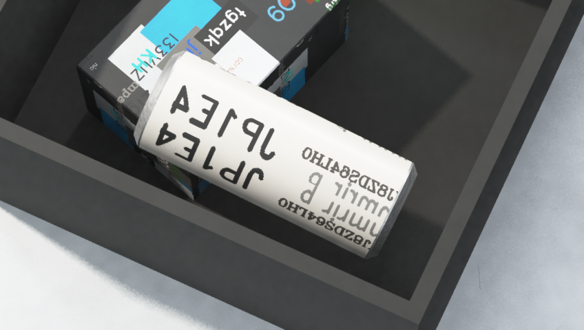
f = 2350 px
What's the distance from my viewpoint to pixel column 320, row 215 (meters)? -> Approximately 1.141 m.
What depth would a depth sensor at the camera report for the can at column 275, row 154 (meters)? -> Approximately 1.136 m.
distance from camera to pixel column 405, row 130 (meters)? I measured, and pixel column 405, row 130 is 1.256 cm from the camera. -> I think there's been a mix-up: it looks like 1.256 m, not 1.256 cm.
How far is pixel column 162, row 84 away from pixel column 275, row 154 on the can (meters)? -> Approximately 0.064 m.
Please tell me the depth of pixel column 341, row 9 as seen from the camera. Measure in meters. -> Approximately 1.223 m.
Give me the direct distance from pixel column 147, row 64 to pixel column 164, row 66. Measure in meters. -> Approximately 0.009 m.
